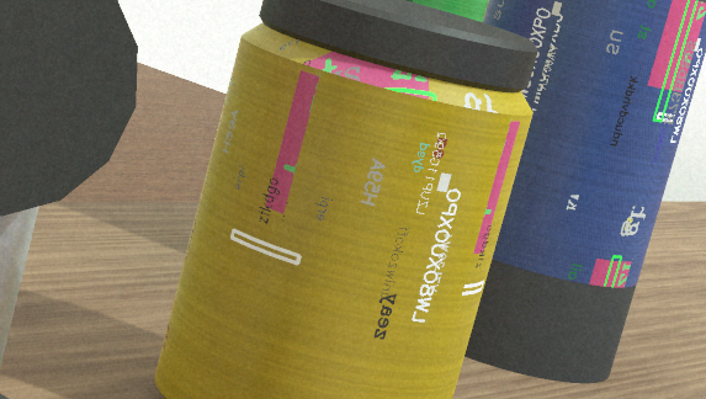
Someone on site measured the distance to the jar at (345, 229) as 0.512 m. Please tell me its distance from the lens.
0.512 m.
